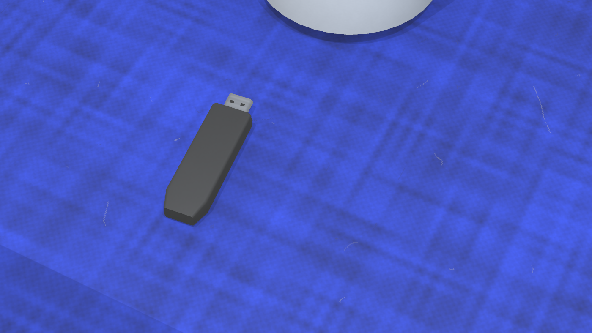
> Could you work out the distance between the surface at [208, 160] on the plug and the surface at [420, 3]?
Around 0.093 m, point to point.
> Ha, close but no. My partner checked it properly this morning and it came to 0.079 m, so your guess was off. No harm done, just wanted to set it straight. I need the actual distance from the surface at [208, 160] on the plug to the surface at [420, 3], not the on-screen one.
That's given as 0.079 m.
